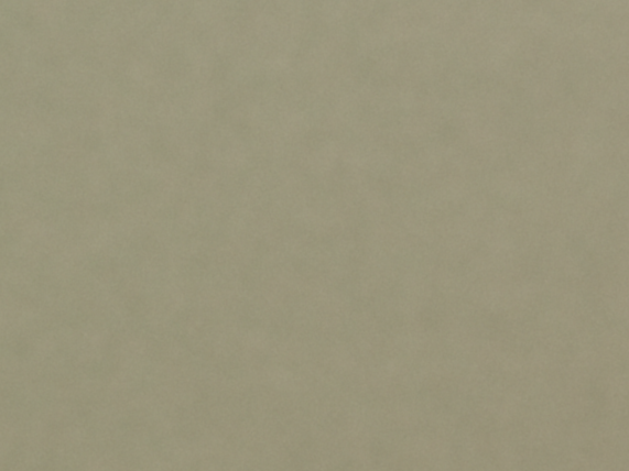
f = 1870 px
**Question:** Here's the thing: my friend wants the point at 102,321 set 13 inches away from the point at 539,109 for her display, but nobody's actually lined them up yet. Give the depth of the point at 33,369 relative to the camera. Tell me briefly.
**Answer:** 42.2 inches, roughly.

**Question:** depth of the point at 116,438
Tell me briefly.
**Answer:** Its depth is about 43.8 inches.

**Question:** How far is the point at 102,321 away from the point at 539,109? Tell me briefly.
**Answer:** Approximately 14 inches.

